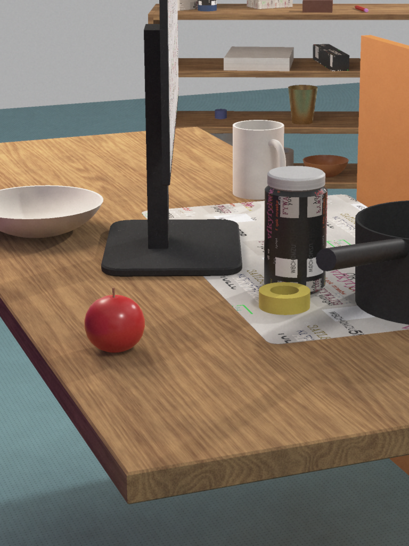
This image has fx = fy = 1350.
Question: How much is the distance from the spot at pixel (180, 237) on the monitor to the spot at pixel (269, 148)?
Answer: 27 cm

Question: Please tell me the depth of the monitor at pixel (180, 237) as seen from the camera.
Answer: 173 cm

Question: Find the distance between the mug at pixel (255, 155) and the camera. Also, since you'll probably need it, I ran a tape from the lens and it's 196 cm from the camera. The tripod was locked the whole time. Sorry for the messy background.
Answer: 196 cm

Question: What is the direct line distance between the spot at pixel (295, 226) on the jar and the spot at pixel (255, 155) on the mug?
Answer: 45 cm

